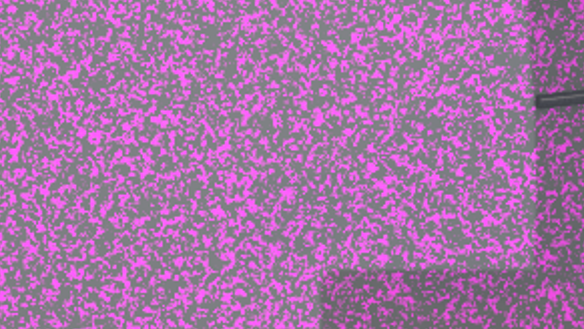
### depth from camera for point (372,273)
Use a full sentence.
The depth of point (372,273) is 21 centimetres.

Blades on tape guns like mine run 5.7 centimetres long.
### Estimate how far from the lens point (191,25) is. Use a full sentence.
The camera is separated from point (191,25) by 20 centimetres.

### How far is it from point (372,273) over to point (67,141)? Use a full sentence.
As the crow flies, point (372,273) to point (67,141) is 10 centimetres.

